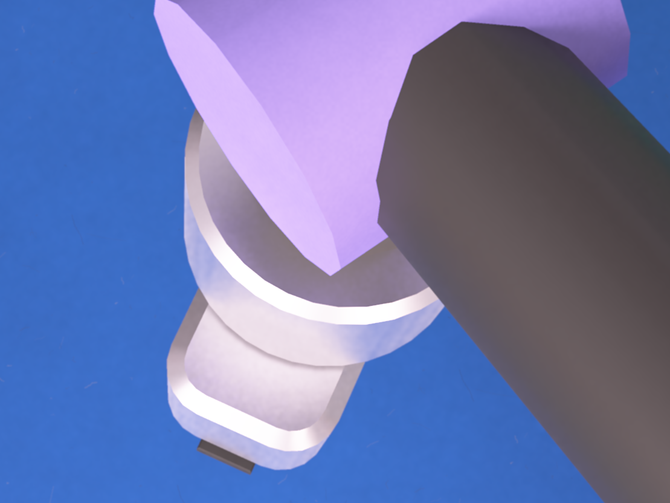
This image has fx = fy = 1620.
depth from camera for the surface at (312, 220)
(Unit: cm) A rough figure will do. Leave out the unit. 27
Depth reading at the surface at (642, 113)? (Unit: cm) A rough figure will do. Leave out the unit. 142
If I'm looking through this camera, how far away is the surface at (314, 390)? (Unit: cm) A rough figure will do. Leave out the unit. 40
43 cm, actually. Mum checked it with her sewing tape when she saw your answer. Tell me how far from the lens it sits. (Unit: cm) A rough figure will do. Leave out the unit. 43
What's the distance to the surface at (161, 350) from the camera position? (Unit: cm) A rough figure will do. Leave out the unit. 146
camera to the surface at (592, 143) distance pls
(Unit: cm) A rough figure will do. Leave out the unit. 27
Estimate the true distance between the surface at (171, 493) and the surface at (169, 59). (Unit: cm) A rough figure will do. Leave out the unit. 41
